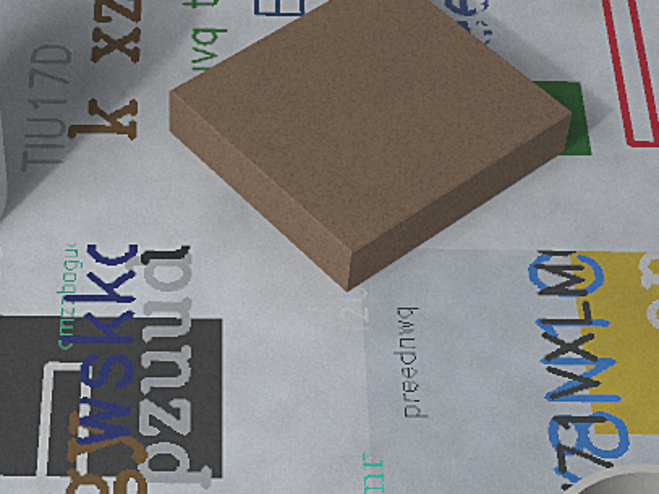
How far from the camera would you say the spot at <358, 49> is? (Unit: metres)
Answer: 0.811
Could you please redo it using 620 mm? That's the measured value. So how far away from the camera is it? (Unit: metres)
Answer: 0.62
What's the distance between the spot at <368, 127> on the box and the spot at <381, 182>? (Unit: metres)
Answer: 0.022
